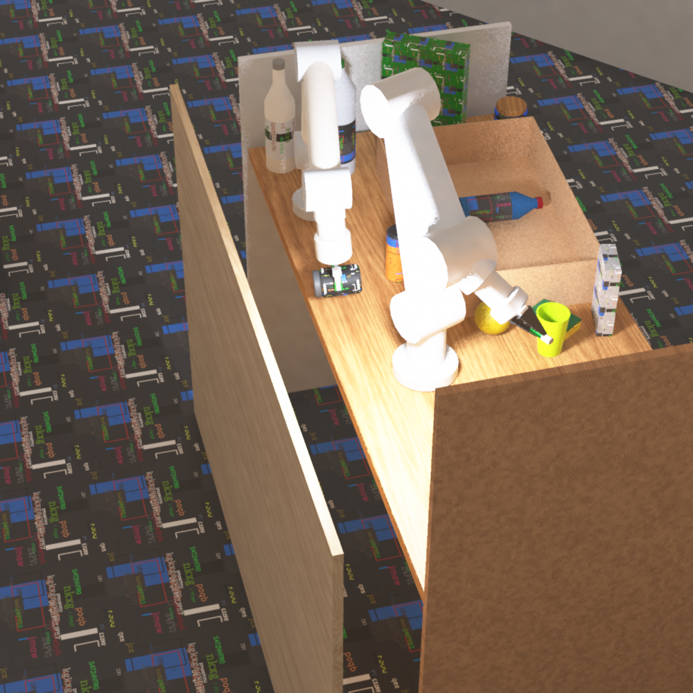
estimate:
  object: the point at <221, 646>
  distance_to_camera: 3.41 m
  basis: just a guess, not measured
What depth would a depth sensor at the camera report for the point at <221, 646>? 4.08 m
